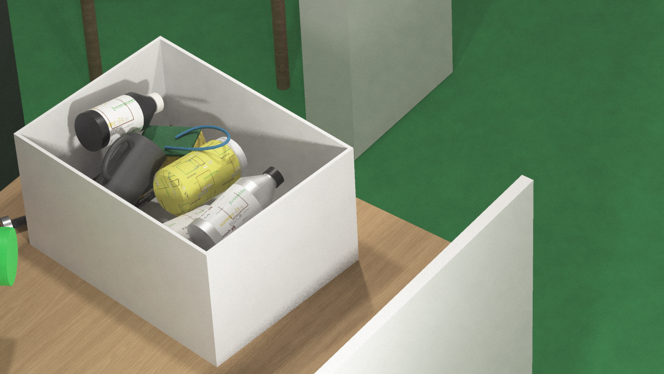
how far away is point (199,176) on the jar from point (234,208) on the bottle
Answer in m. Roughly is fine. 0.1 metres
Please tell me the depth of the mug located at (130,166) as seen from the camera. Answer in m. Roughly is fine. 4.3 metres
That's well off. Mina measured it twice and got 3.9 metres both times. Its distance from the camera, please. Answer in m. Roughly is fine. 3.9 metres
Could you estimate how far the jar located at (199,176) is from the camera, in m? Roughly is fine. 3.9 metres
